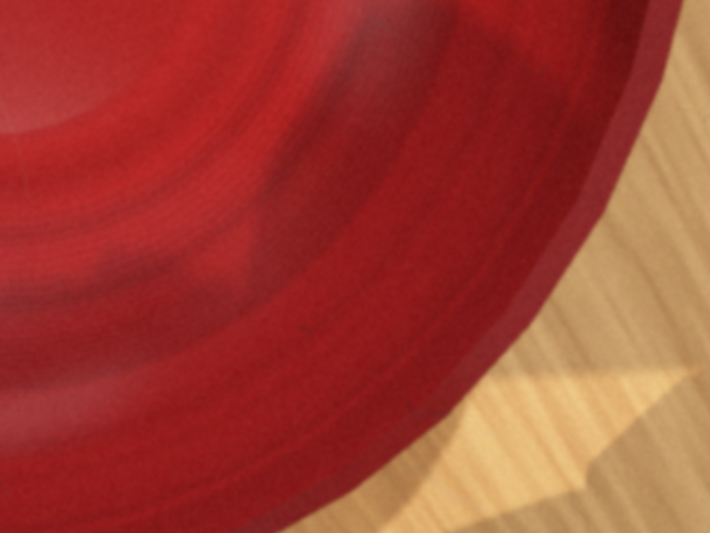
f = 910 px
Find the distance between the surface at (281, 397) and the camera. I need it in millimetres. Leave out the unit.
106
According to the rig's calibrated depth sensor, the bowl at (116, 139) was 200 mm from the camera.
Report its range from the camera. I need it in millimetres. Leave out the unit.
200
